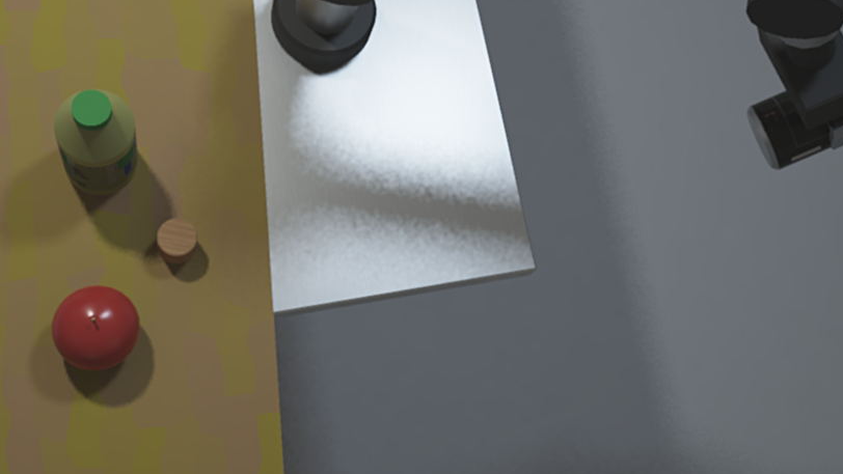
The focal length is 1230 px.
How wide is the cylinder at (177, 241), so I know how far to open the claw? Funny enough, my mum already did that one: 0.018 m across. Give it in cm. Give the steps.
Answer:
True size ≈ 1.8 cm, as given
No estimate is needed, so the answer is 1.8 cm.
